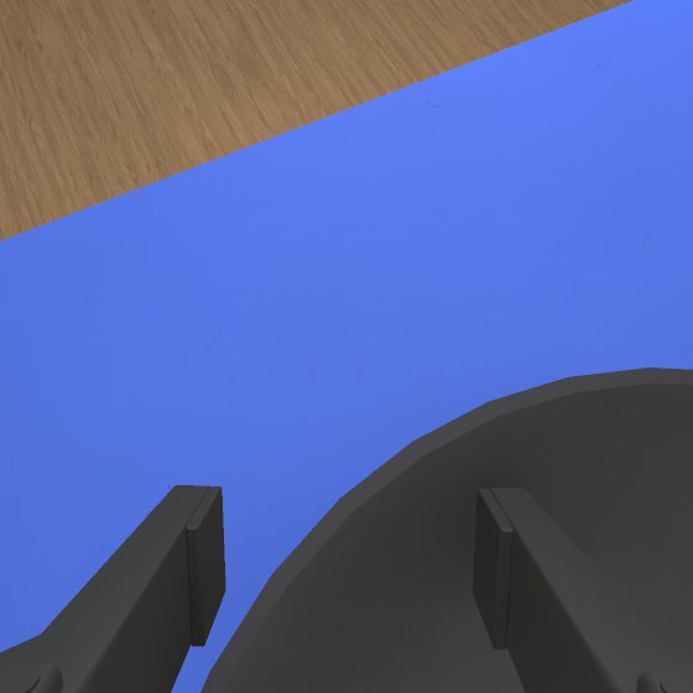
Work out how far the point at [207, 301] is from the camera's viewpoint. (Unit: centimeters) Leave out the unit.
14.6

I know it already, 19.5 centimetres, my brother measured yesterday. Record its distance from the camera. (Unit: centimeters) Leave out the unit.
19.5

